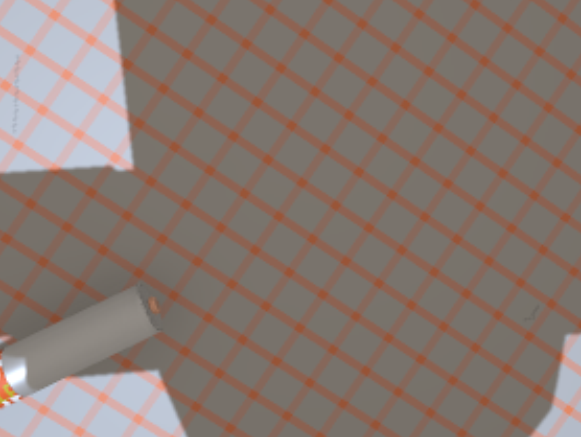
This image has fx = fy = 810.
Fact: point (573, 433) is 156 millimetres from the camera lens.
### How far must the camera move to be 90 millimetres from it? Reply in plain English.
Going by the figure you gave, it's 66 millimetres.

